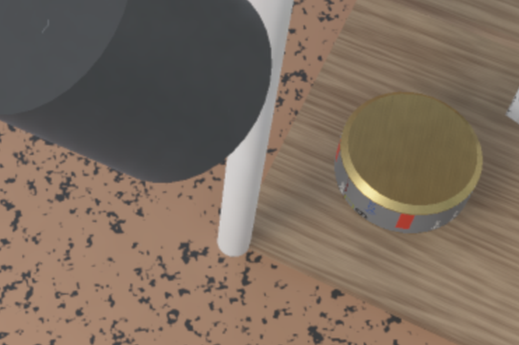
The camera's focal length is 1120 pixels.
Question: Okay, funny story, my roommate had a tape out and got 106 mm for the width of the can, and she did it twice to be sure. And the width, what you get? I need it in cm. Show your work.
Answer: True size ≈ 10.6 cm (as stated)
Answer: 10.6 cm
